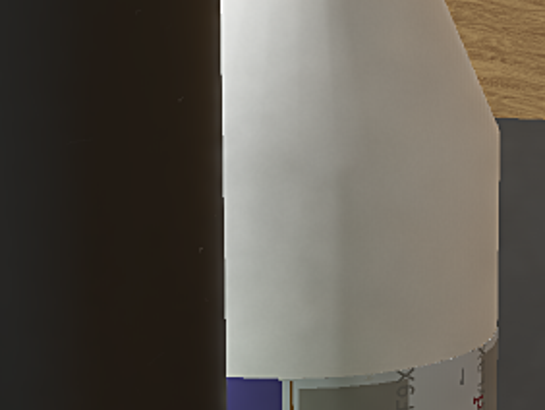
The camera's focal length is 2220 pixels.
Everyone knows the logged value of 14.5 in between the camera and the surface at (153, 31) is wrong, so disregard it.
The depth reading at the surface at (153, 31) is 10.9 in.
